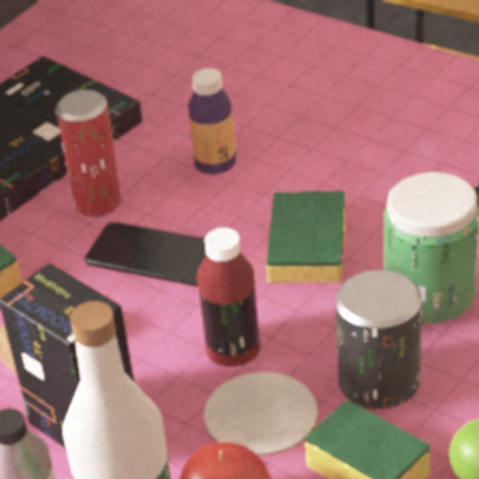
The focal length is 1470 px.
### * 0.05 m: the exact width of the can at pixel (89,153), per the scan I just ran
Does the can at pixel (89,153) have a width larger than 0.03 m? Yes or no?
Yes

